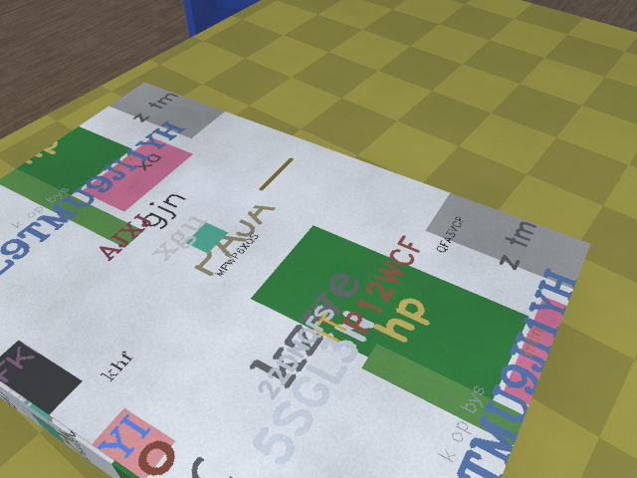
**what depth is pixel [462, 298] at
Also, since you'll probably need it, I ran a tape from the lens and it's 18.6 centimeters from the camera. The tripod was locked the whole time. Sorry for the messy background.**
18.6 centimeters

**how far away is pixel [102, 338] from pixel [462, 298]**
11.3 centimeters

